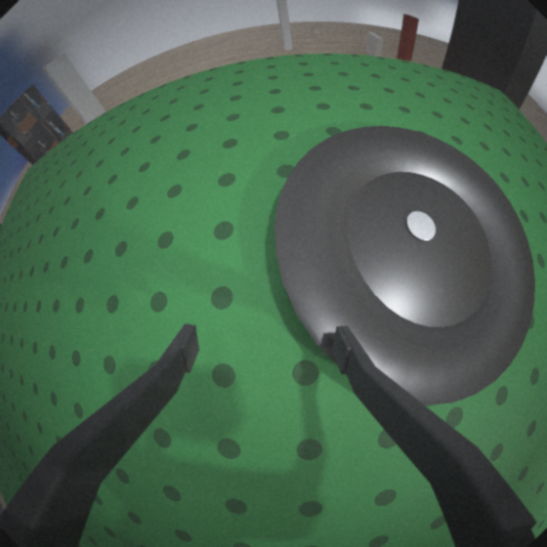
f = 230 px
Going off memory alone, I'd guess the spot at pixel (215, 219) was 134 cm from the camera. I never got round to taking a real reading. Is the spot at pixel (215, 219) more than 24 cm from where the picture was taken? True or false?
false
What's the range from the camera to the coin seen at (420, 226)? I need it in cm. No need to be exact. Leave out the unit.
13
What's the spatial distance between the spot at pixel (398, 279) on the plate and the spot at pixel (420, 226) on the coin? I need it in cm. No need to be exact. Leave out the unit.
4
